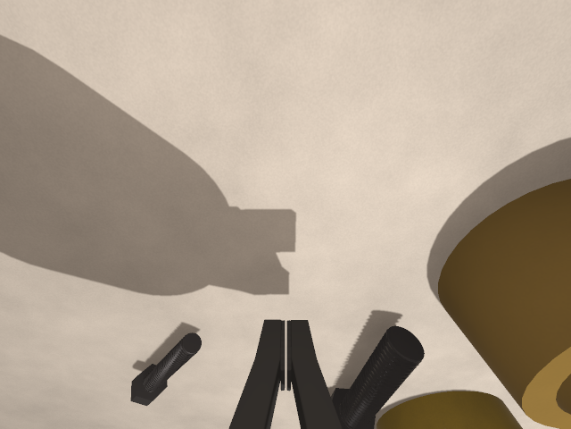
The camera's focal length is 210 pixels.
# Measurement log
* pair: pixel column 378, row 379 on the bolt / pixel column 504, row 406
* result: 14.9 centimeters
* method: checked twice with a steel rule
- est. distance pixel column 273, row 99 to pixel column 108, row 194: 7.9 centimeters.
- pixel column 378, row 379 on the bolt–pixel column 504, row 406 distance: 14.9 centimeters.
